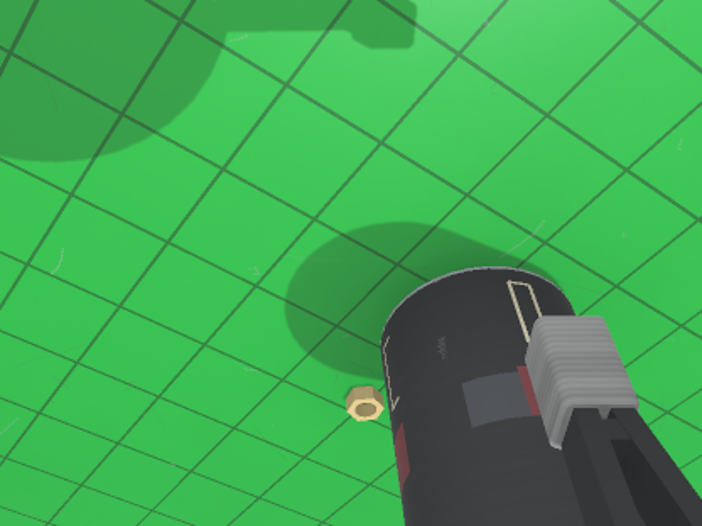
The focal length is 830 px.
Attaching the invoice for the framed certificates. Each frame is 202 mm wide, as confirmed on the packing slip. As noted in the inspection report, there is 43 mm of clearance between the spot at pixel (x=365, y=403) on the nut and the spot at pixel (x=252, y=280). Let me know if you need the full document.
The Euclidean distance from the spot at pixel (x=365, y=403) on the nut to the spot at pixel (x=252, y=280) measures 43 mm.
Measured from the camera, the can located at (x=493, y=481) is 121 mm away.
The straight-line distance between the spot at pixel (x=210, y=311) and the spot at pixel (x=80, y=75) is 54 mm.
